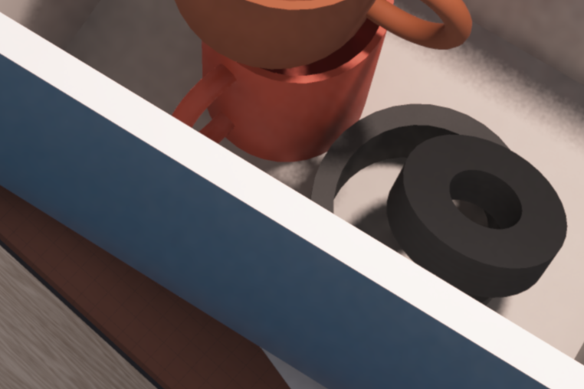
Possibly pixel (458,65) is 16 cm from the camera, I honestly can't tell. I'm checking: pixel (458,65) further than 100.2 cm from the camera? No
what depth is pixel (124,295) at 67.7 cm
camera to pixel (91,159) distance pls 53.3 cm
